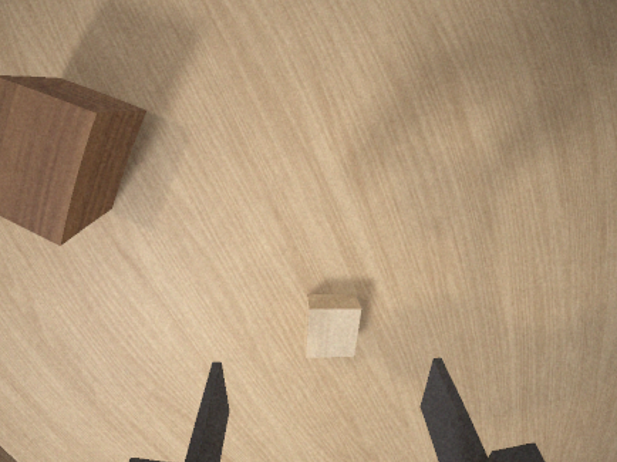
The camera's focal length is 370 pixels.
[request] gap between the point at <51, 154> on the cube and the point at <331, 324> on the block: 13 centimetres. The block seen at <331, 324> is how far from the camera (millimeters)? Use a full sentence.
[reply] The distance from the camera to the block seen at <331, 324> is 160 millimetres.
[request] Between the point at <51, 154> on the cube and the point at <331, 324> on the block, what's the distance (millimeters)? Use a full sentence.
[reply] The segment joining the point at <51, 154> on the cube and the point at <331, 324> on the block has a length of 130 millimetres.
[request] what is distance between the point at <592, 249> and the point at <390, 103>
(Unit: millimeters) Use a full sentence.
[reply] Between the point at <592, 249> and the point at <390, 103>, the distance is 152 millimetres.
